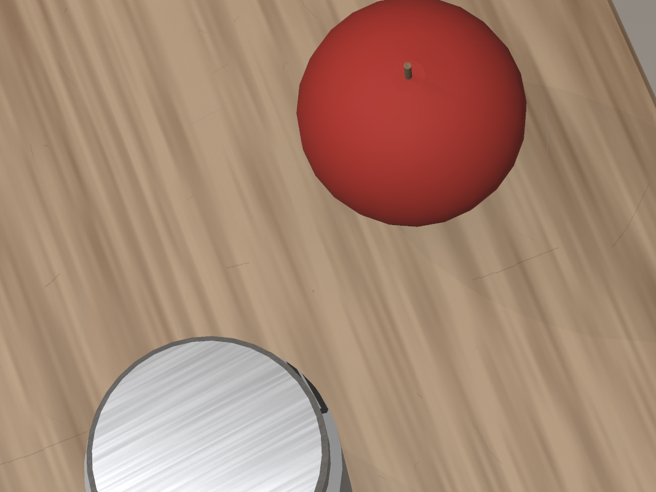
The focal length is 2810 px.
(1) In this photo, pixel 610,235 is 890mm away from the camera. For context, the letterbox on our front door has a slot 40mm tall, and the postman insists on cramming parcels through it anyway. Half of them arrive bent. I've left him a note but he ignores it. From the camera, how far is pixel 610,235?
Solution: 890mm
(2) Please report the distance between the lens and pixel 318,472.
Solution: 768mm
